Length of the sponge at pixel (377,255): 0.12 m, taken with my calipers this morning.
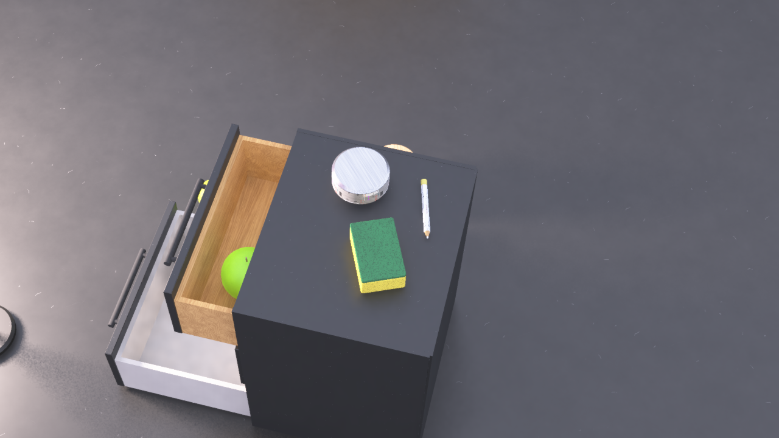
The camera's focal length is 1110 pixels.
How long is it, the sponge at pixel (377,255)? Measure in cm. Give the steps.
Actual size ≈ 12.0 cm (as stated)
Answer: 12.0 cm
